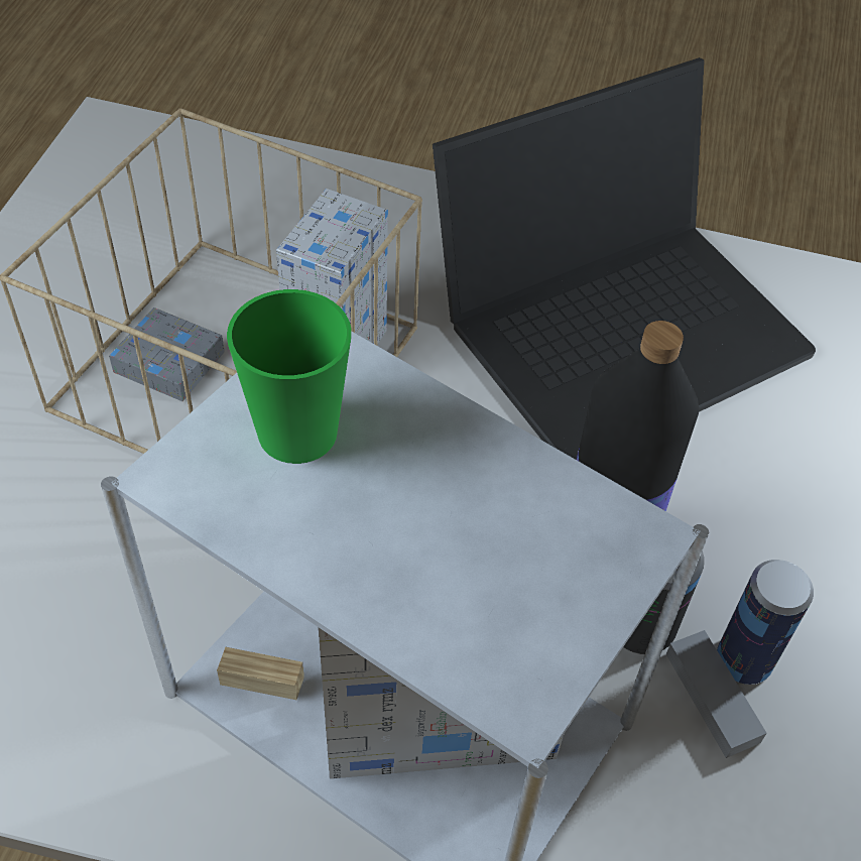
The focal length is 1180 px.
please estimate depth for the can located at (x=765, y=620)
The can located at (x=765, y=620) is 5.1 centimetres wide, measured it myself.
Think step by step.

Physical span = 5.1 cm (from the question)
Edges: (736, 608), (792, 636)
Apparent span = sqrt((792 - 736)**2 + (636 - 608)**2) = 63 px
Depth = focal length * physical span / apparent span = 1180 * 5.1 / 63 = 95.5 cm
